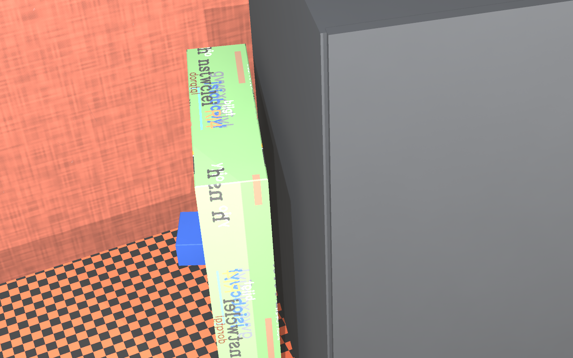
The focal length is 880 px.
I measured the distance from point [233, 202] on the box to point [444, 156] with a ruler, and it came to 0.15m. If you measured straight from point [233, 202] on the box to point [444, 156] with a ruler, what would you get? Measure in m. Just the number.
0.15
